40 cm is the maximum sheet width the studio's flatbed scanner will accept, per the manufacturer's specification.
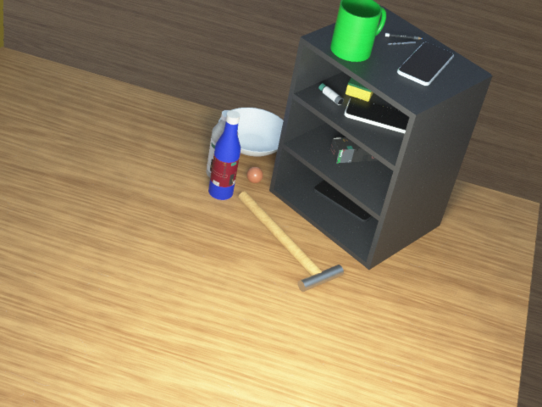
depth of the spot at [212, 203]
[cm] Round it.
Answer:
249 cm
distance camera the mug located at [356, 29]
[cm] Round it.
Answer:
218 cm
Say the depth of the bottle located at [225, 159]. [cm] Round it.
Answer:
242 cm
